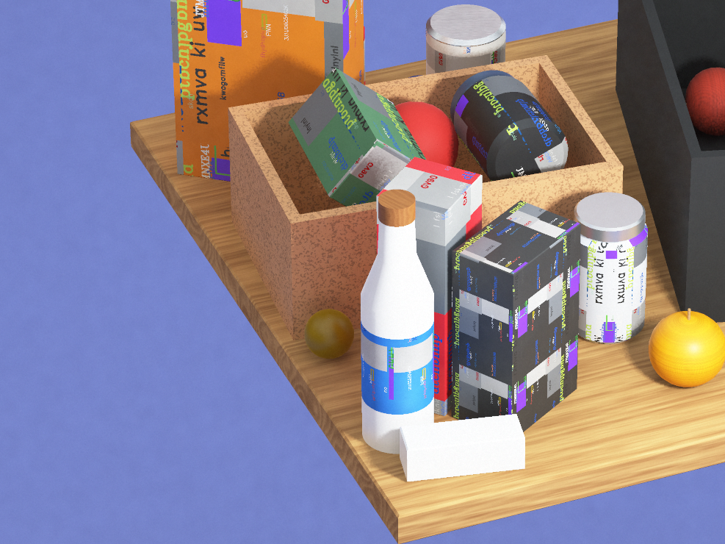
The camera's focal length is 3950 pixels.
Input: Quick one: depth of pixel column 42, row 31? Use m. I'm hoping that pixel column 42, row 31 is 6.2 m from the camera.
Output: 5.6 m
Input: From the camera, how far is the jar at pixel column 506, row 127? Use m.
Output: 3.42 m
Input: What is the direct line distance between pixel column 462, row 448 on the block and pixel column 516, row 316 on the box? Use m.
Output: 0.12 m
